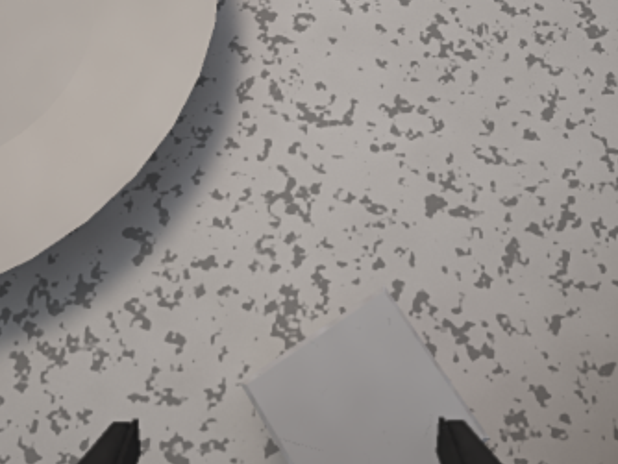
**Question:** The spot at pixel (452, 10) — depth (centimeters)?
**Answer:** 19.7cm

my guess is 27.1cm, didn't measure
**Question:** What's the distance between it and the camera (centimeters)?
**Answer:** 19.7cm

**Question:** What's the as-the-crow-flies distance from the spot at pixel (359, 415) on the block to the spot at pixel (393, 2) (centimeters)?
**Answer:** 13.5cm

